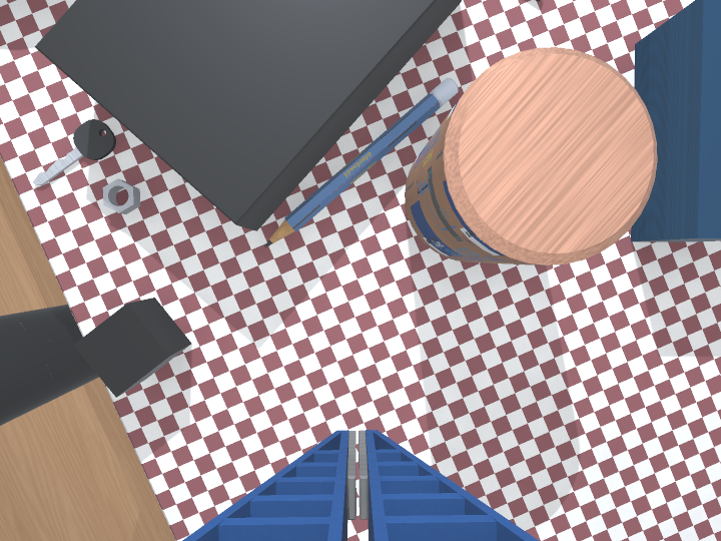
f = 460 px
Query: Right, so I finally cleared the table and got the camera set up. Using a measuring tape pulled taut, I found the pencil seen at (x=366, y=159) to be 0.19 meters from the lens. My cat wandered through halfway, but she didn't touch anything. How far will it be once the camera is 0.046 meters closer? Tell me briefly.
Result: That would be 0.144 meters.
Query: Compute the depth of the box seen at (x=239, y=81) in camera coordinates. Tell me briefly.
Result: 0.156 meters from the camera.
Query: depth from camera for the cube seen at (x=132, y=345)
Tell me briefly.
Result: The depth is 0.171 meters.
